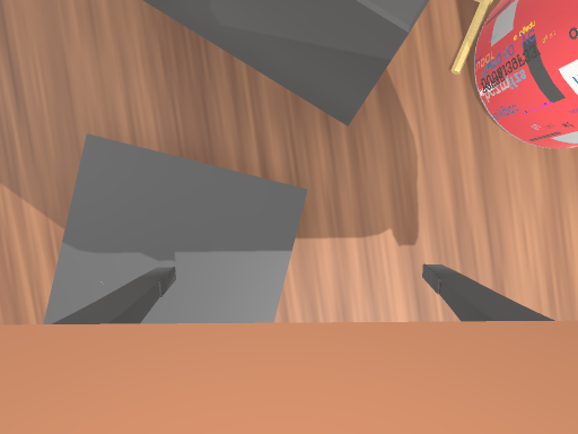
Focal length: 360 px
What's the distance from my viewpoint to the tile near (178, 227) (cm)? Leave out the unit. 15.7
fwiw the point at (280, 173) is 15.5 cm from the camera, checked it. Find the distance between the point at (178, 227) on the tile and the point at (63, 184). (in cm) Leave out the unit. 5.7
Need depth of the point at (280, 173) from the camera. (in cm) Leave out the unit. 15.5
